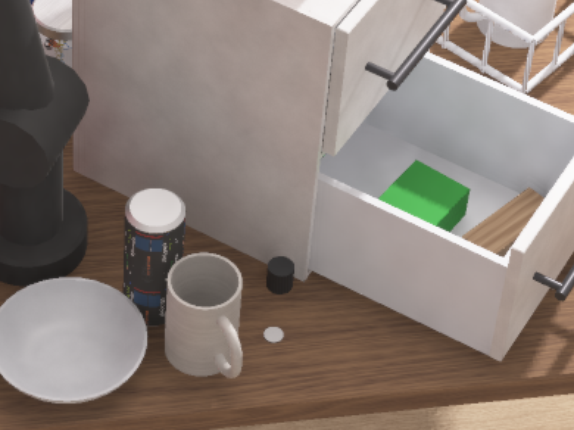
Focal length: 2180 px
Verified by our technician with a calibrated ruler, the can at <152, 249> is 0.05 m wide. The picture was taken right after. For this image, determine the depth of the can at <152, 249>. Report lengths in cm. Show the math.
True size = 5.0 cm (as stated)
Opposite edges: (124, 257), (183, 257)
Size in the image = 183 - 124 = 59 px
Depth = focal length * true size / size in the image = 2180 * 5.0 / 59 = 184.7 cm
